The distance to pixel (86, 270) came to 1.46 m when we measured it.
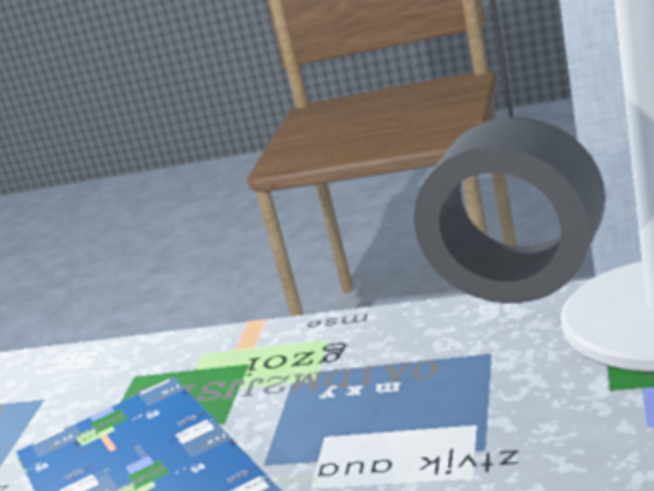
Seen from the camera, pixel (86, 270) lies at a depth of 1.46 m.
